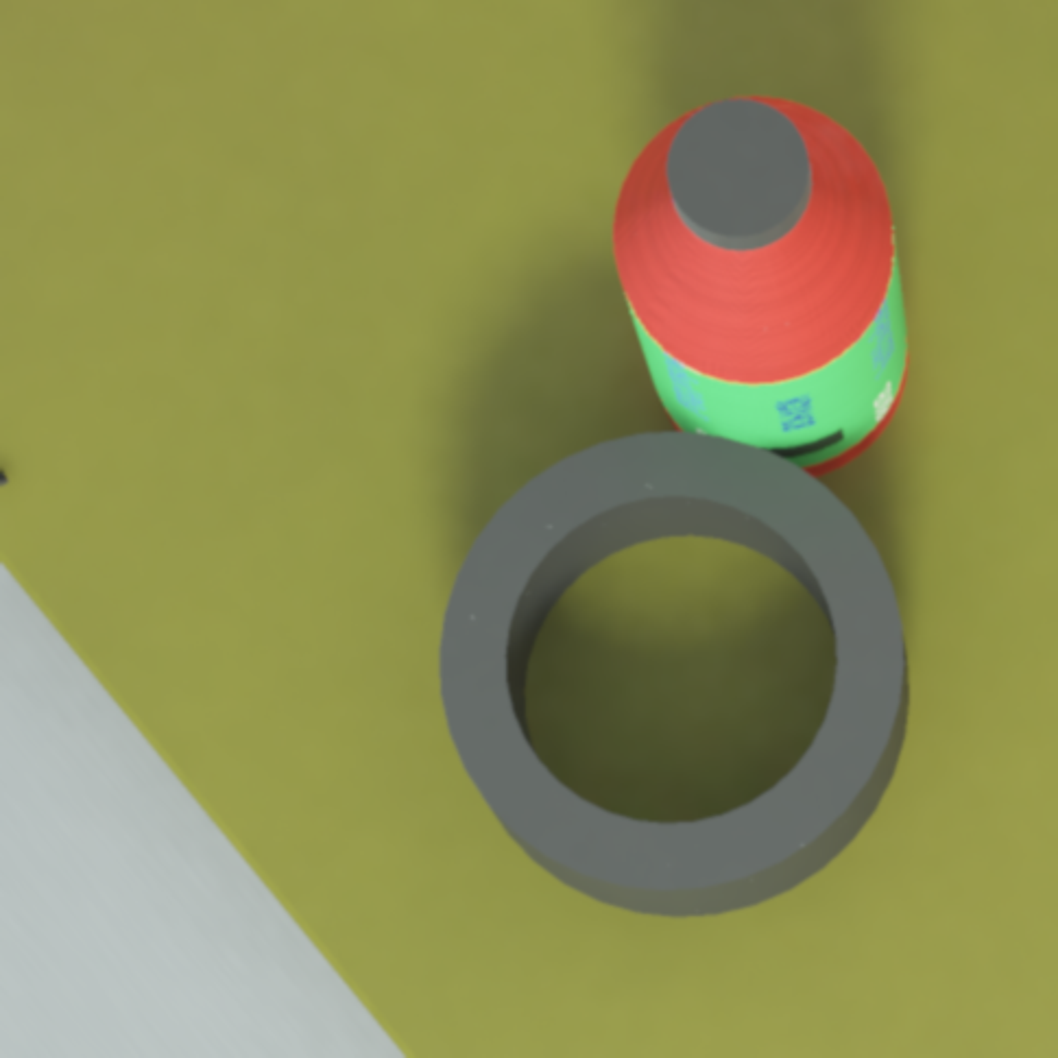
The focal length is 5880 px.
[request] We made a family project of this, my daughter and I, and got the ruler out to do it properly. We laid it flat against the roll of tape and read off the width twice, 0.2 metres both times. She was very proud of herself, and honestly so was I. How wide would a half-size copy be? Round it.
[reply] 0.1 metres
